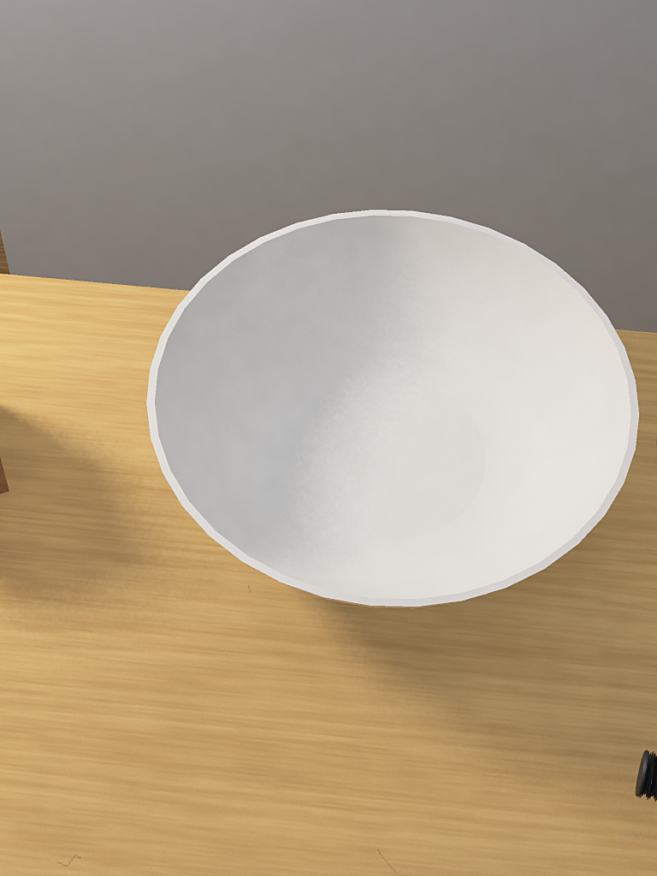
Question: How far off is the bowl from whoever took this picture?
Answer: 671 mm from the camera.

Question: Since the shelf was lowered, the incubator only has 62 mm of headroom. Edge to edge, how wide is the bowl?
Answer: Somewhere near 184 mm.

